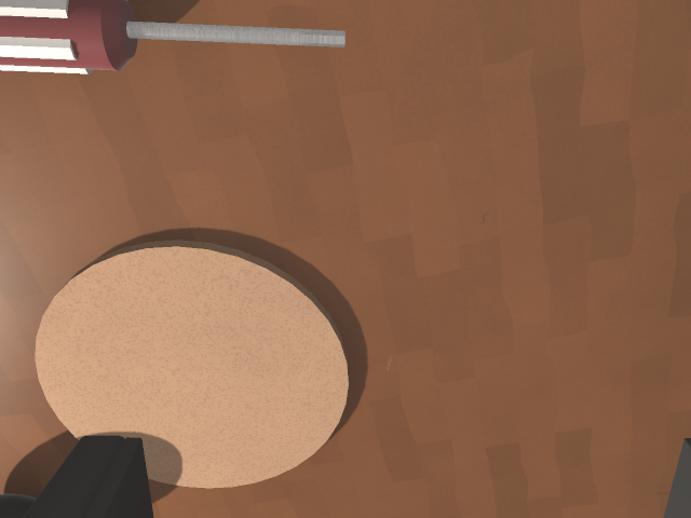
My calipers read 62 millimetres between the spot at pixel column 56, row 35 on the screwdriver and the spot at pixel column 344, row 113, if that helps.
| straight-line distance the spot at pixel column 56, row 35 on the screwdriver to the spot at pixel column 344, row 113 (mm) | 62 |
